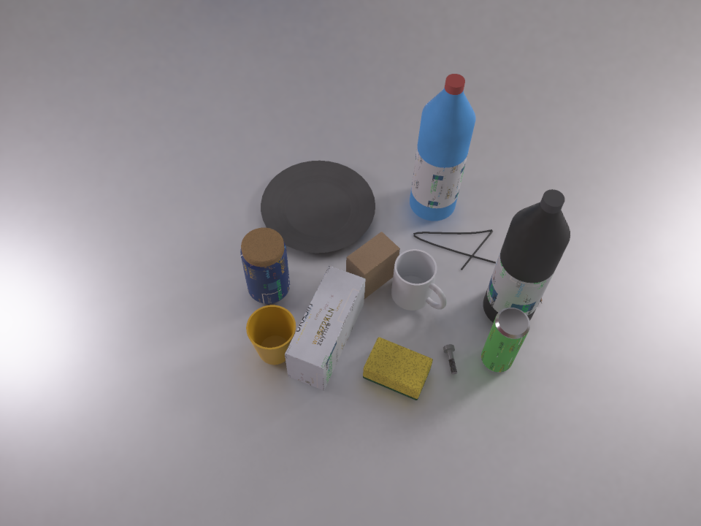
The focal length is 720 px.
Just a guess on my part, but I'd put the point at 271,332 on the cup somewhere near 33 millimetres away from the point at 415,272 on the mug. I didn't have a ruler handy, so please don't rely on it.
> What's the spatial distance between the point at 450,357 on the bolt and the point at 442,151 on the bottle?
about 339 millimetres
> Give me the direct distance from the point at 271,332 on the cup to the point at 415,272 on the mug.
about 274 millimetres
